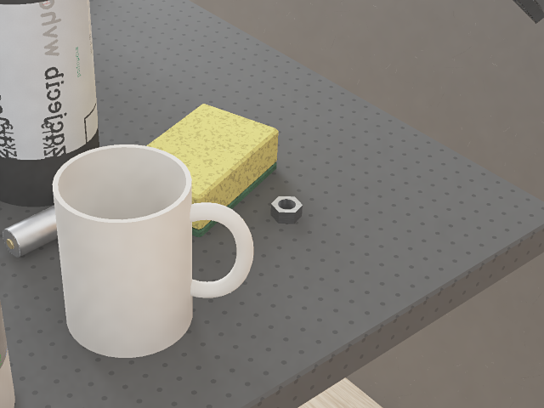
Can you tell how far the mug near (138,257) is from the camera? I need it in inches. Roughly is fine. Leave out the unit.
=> 22
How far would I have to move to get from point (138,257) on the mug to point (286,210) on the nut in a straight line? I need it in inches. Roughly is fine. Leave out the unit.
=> 7
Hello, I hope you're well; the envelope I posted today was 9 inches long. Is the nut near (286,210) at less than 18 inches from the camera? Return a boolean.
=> false
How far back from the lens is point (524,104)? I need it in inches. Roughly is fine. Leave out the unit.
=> 47
